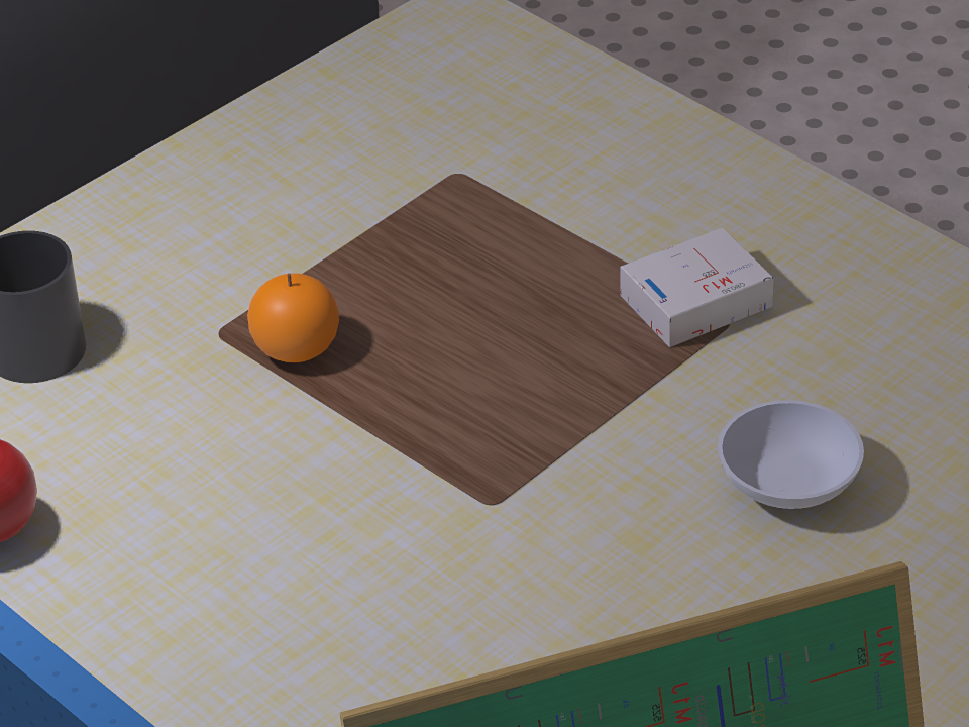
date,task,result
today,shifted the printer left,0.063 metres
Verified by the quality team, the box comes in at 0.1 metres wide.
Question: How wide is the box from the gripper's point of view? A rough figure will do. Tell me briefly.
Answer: 0.1 metres

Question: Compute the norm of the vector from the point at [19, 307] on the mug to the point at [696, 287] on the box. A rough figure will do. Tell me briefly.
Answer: Straight line: 0.5 metres.

